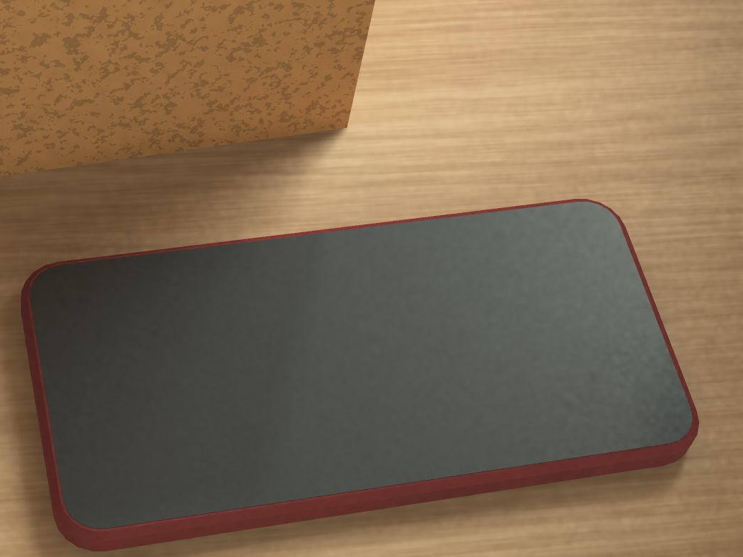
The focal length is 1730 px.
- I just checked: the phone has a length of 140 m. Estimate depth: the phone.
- 374 mm.
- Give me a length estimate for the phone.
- 140 m can't be right. It looks like about 141 mm.
